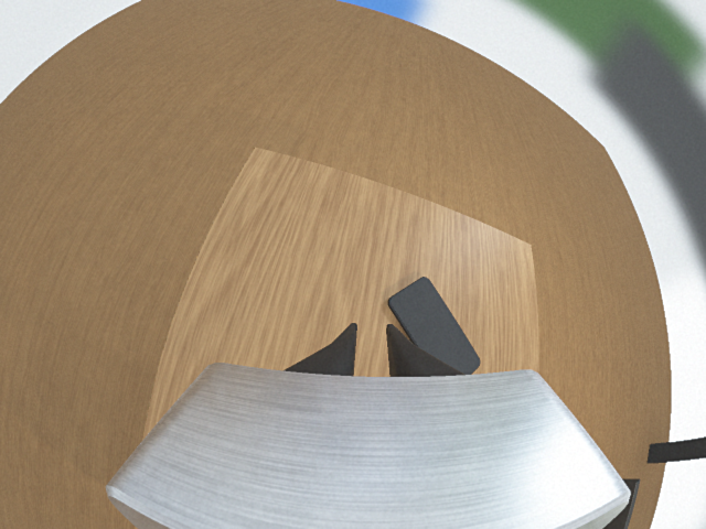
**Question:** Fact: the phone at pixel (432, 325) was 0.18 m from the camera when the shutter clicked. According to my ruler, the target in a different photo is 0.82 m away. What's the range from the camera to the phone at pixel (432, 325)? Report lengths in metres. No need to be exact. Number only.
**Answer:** 0.18

